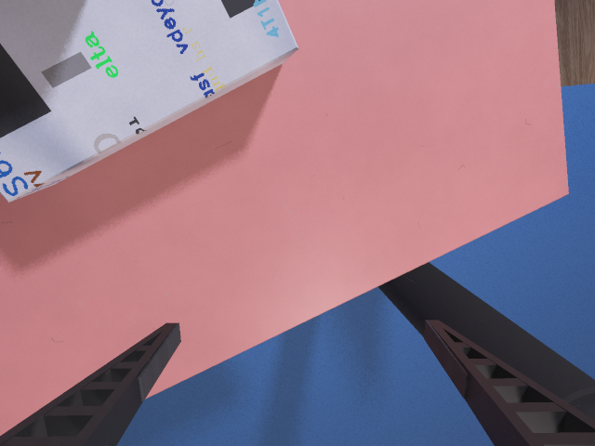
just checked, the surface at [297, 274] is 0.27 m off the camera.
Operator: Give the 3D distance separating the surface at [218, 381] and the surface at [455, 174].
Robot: 1.551 m
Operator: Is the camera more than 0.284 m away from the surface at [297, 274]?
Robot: no
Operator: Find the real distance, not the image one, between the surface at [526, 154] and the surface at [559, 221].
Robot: 1.781 m
